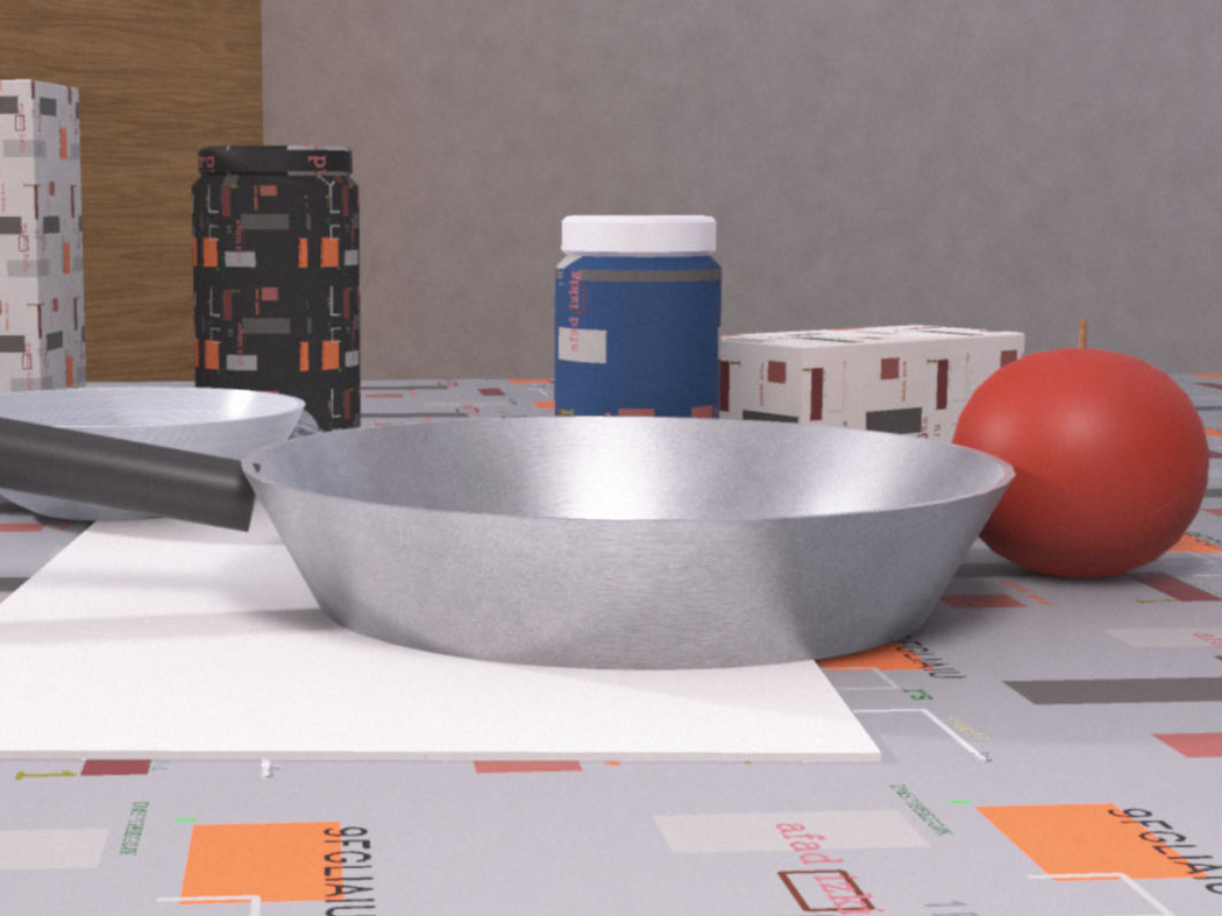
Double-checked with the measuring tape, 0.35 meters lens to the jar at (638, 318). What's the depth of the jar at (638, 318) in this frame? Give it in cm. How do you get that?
Distance = 35.0 cm (from the question)
No estimate is needed, so the answer is 35.0 cm.
